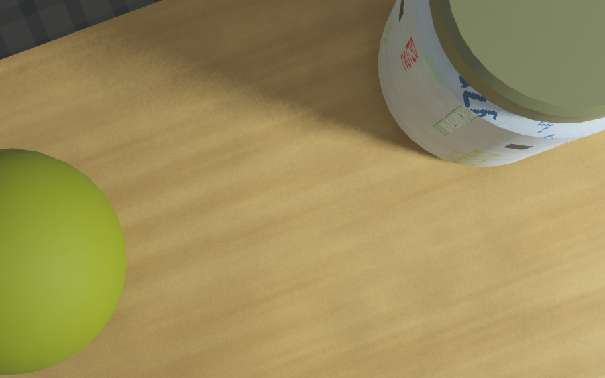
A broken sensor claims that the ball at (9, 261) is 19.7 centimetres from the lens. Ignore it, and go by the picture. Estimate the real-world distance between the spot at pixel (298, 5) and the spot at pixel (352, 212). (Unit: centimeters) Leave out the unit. 7.1
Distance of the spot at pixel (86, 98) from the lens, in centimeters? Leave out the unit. 33
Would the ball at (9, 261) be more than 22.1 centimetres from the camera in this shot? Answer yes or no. Yes.
